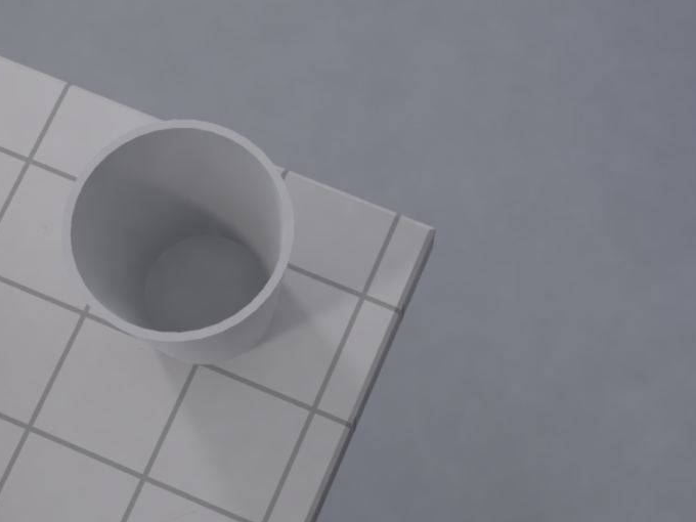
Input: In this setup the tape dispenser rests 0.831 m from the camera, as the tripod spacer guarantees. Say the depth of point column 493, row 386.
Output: About 1.431 m
